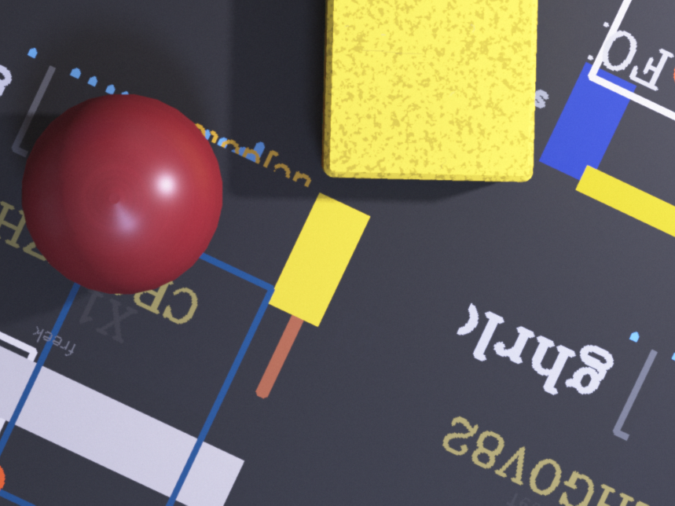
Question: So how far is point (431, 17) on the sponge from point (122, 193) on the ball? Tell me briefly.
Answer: Close to 0.121 m.

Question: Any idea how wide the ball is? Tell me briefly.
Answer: Roughly 0.065 m.

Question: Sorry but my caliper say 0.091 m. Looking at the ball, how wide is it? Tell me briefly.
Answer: 0.091 m wide.

